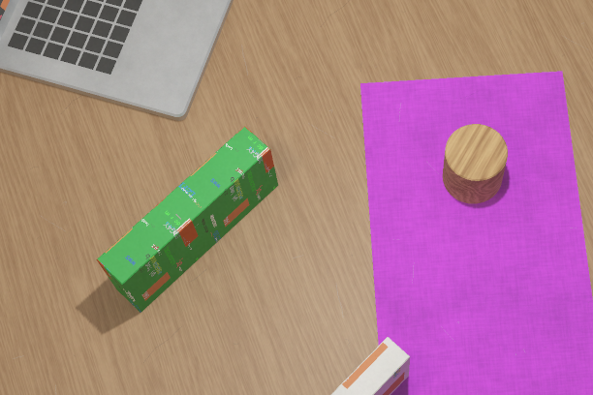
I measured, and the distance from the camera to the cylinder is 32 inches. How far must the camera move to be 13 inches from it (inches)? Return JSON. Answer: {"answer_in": 19}
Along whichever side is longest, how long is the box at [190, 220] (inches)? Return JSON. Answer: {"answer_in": 5.5}
